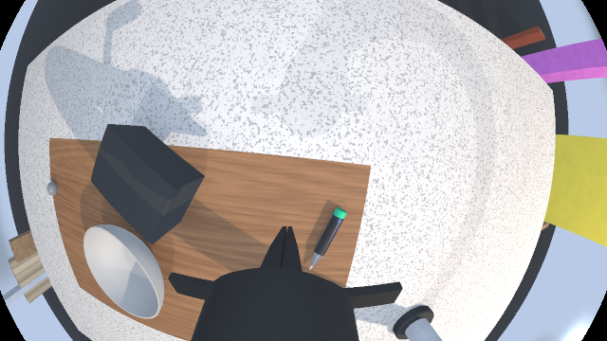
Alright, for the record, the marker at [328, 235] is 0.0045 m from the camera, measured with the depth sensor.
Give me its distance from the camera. It looks closer to 0.234 m, so I'd double-check that 0.0045 m.
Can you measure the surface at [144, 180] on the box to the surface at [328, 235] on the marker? About 0.21 m.
